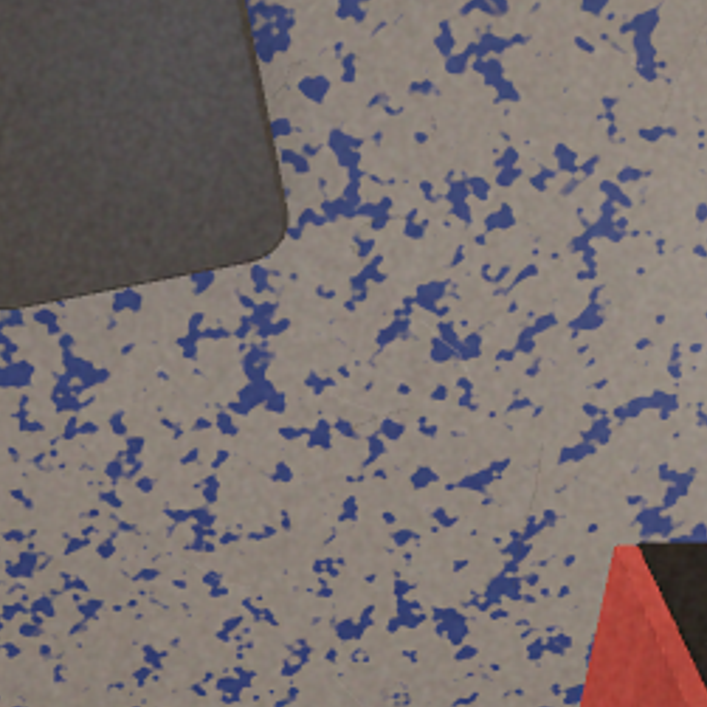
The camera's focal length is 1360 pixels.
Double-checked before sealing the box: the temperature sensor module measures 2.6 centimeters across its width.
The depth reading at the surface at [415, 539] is 34.4 centimeters.
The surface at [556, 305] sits 31.7 centimeters from the camera.
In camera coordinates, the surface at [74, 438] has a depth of 31.9 centimeters.
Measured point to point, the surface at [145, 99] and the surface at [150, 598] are 13.4 centimeters apart.
